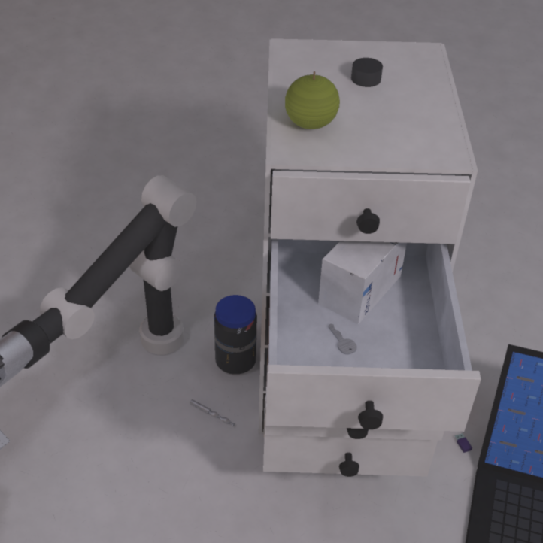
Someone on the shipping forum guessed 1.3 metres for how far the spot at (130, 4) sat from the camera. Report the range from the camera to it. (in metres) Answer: approximately 2.424 metres
